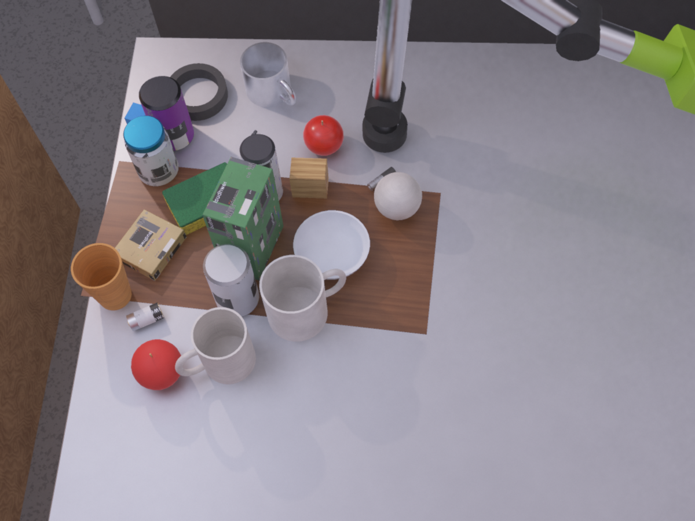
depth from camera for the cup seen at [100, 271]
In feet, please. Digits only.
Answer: 4.5
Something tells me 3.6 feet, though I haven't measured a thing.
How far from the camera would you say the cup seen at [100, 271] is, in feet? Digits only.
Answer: 4.5
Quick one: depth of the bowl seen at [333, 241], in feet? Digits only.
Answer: 4.7
